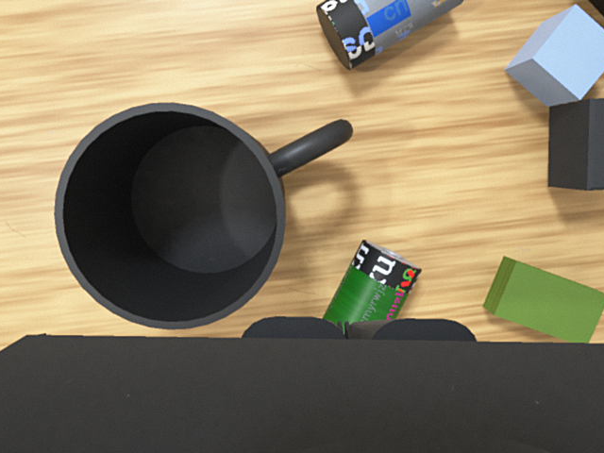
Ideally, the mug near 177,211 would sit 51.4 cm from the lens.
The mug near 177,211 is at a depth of 25.8 cm.
